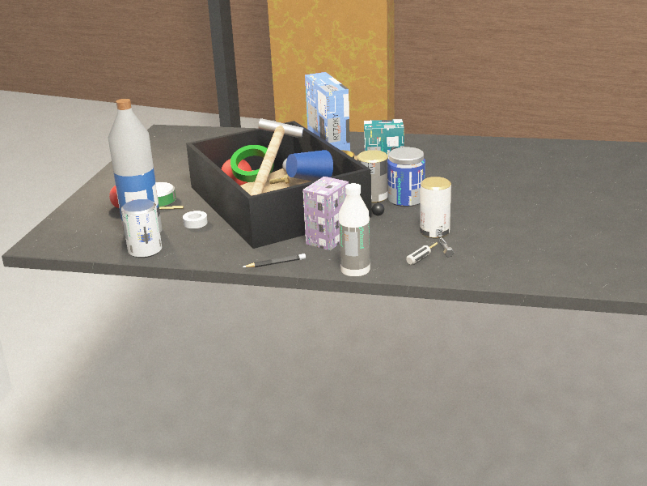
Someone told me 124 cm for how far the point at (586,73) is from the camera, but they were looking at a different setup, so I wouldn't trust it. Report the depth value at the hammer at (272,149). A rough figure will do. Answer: 206 cm
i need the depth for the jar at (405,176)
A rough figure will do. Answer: 200 cm
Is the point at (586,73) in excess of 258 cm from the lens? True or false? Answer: True
